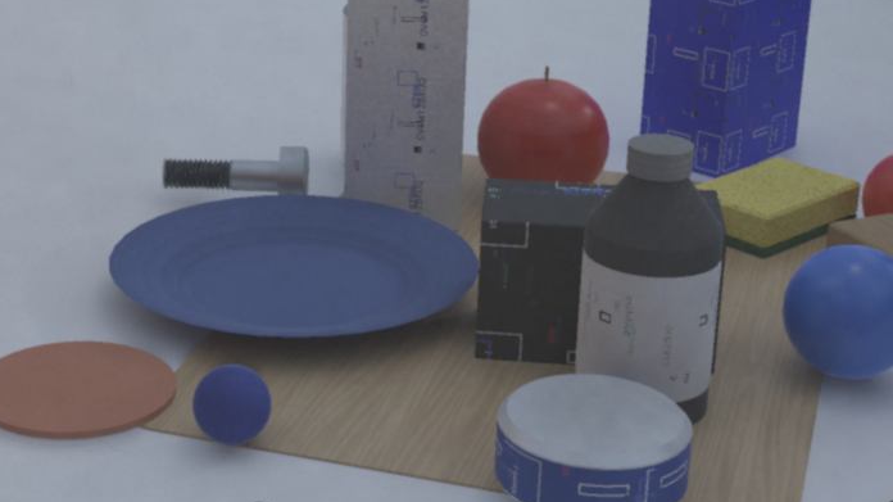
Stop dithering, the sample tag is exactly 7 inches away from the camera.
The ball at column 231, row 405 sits 32 inches from the camera.
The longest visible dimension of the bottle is 5 inches.
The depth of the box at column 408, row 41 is 42 inches.
